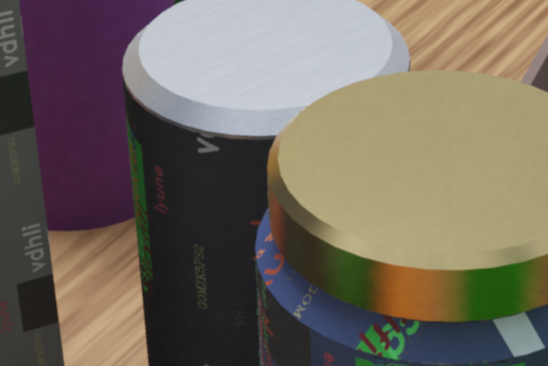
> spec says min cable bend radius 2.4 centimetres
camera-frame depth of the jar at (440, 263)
I'd say 27.9 centimetres.
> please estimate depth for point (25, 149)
Roughly 33.9 centimetres.
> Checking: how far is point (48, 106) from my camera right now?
Looks like 50.7 centimetres.
